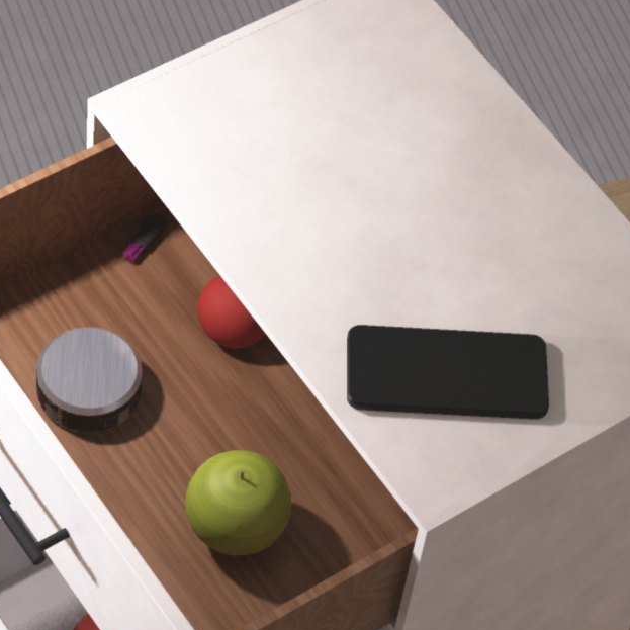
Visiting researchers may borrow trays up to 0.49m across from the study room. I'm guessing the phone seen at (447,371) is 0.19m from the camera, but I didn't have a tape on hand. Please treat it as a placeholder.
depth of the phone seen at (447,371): 1.98m
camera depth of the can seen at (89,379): 2.11m
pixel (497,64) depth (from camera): 3.89m
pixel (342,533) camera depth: 2.09m
